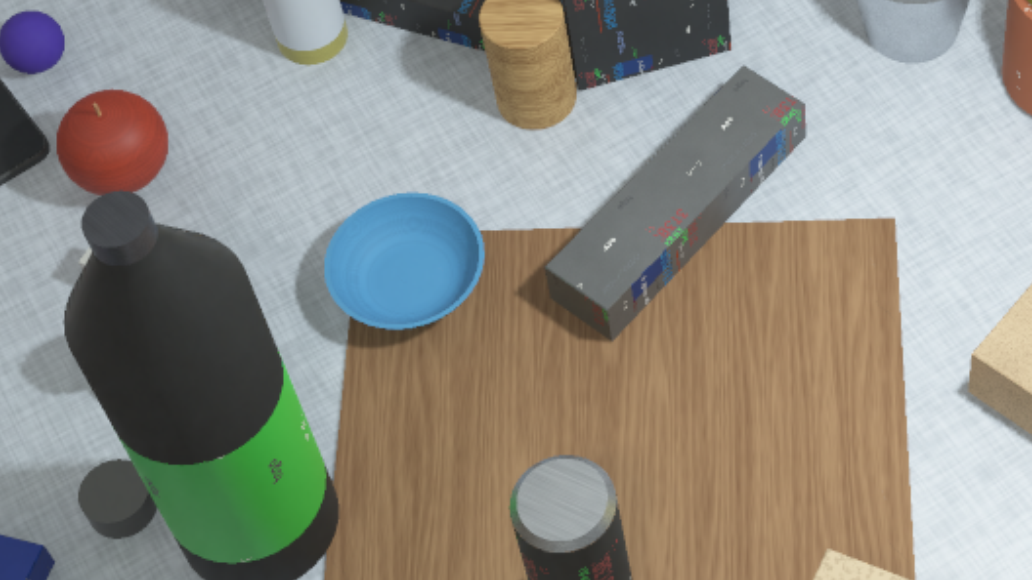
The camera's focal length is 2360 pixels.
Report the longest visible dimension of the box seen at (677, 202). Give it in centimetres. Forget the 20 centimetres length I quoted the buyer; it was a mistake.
Approximately 18.6 centimetres
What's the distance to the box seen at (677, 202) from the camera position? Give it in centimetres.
Approximately 138.2 centimetres
